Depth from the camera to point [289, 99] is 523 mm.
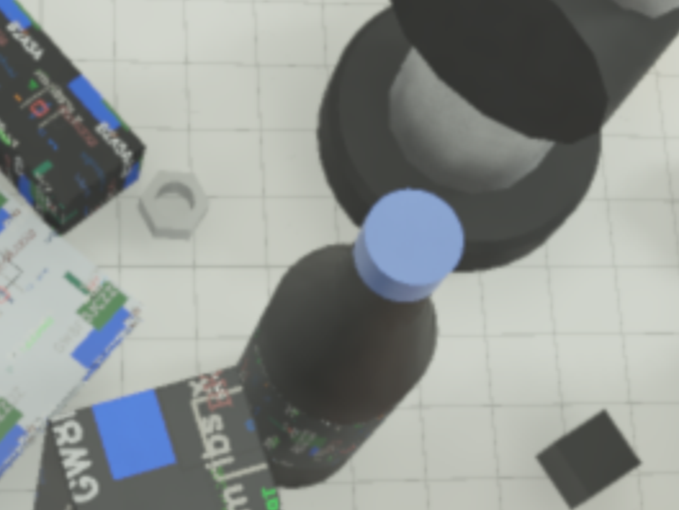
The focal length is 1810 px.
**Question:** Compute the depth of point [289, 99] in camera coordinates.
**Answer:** 523 mm

